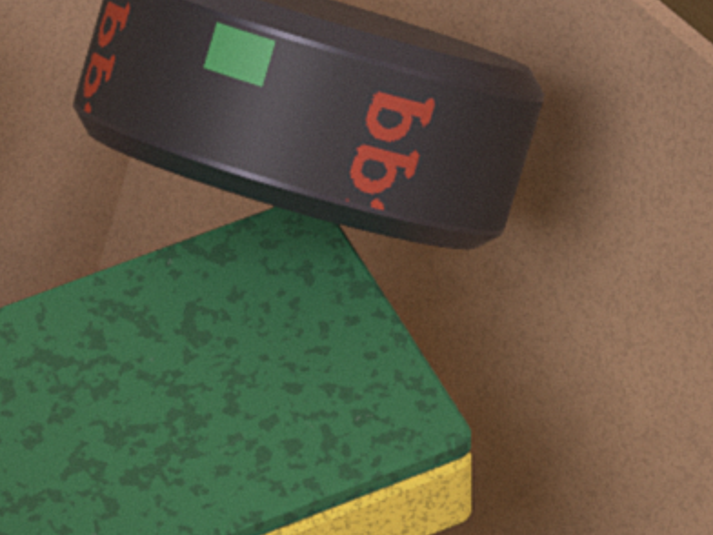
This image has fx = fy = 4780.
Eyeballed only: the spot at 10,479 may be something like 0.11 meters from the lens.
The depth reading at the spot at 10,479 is 0.865 meters.
